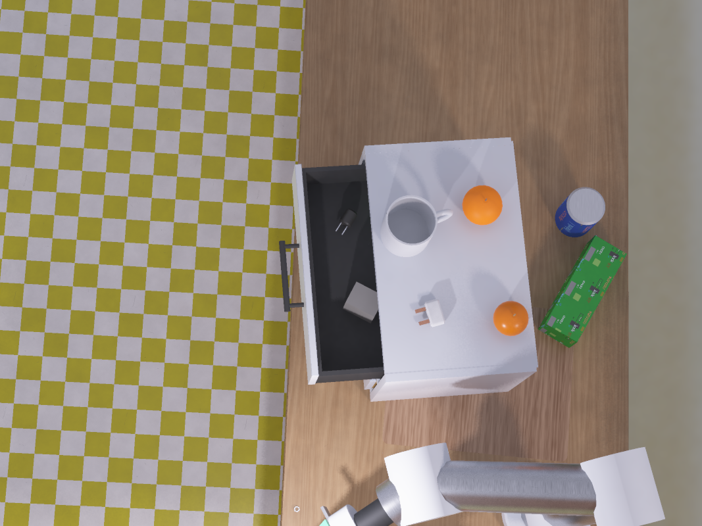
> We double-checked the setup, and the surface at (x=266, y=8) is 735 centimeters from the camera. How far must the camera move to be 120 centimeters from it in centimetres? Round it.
615 centimeters
